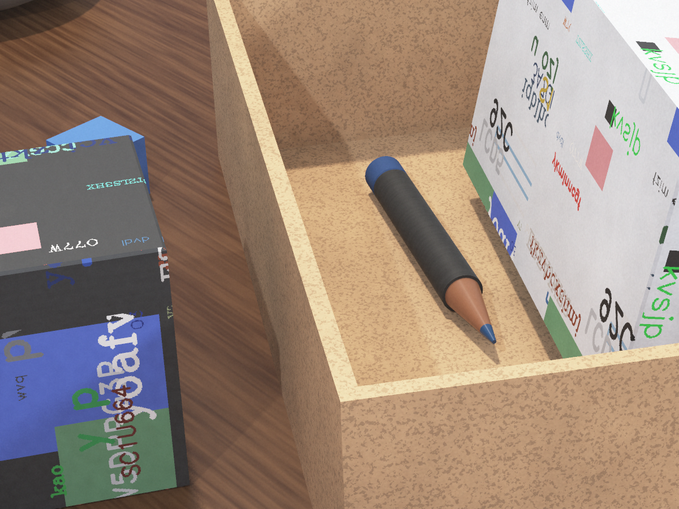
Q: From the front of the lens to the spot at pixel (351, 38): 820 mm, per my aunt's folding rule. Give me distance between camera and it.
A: 820 mm
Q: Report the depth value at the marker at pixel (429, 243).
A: 732 mm
